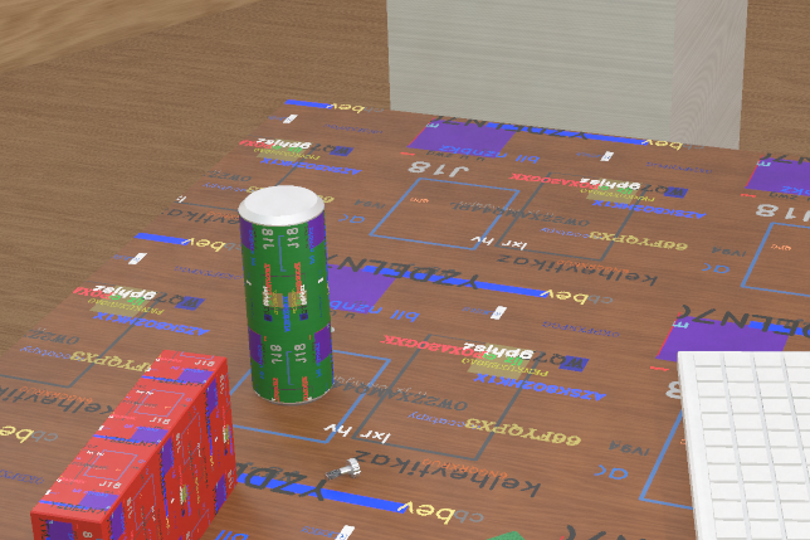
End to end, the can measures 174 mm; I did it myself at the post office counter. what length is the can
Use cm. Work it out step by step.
Physical size = 17.4 cm (your figure)
Answer: 17.4 cm
